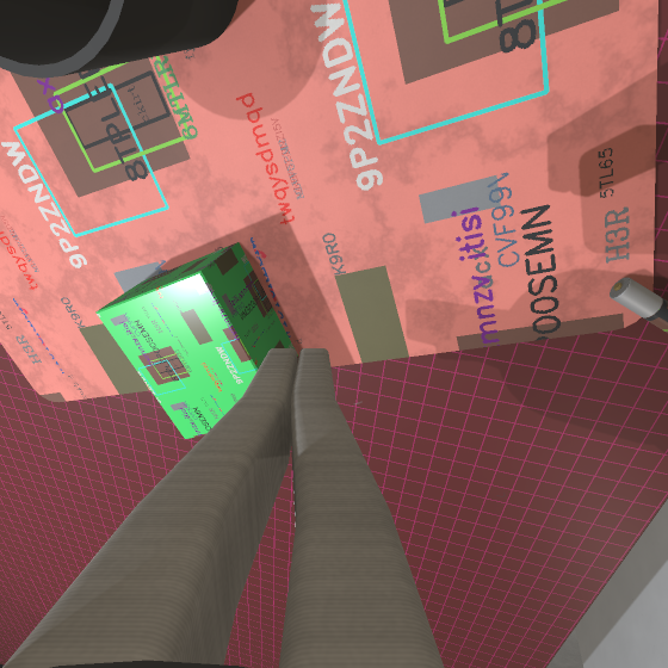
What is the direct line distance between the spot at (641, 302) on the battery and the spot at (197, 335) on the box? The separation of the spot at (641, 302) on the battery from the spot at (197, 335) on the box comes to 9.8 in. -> 9.8 in.
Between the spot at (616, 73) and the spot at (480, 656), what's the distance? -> 20.9 in.
